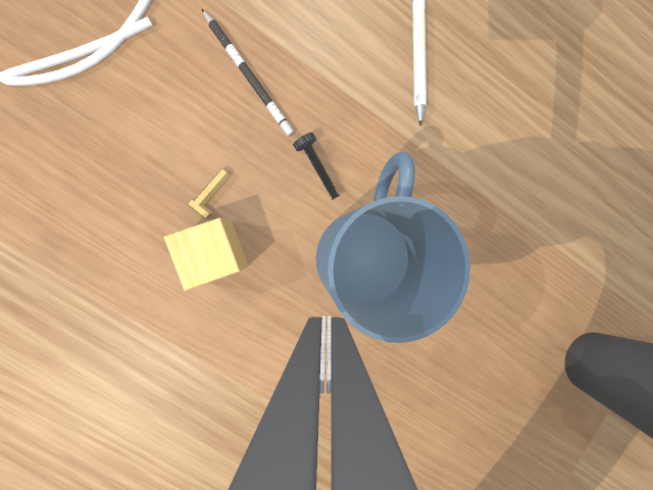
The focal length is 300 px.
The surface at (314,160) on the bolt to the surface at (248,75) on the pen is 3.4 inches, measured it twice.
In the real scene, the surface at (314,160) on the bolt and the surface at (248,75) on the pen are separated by 3.4 inches, point to point.
